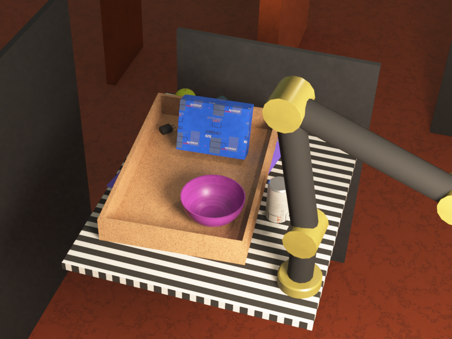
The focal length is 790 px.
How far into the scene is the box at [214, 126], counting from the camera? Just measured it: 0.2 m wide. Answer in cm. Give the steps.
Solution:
Physical size = 20.0 cm (as stated)
Edges: (178, 121), (250, 132)
Size in pixels = √((250 - 178)² + (132 - 121)²) = 73 px
Depth = focal length · physical size / size in pixels = 790 · 20.0 / 73 = 216.4 cm
